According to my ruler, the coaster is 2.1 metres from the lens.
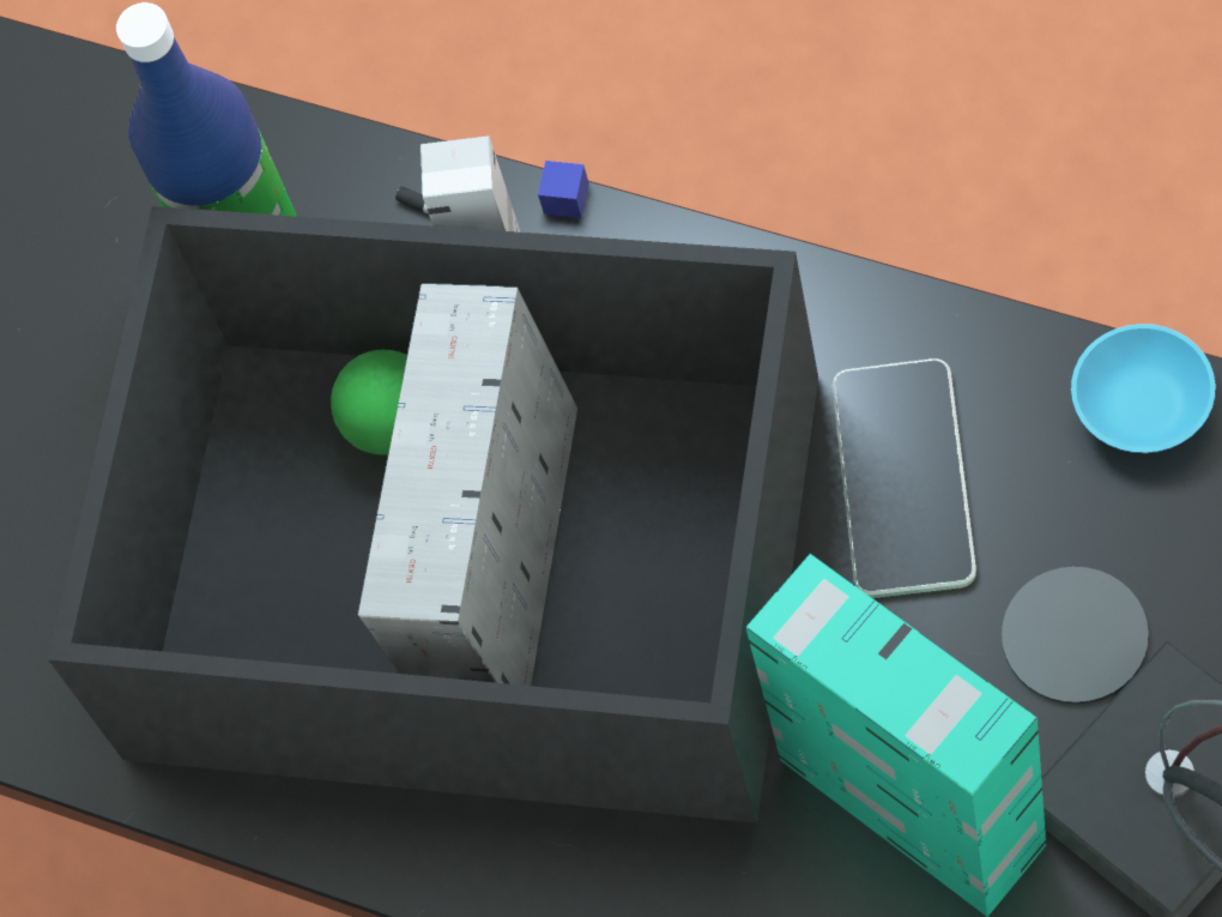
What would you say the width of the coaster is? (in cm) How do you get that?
Distance from the camera ≈ 210.0 cm (from the question)
Opposite edges: (1002, 635), (1147, 635)
Size in the image = 1147 - 1002 = 145 px
Focal length ≈ 3540 px
Physical size = distance from the camera × size in the image / focal length = 210.0 × 145 / 3540 = 8.6 cm
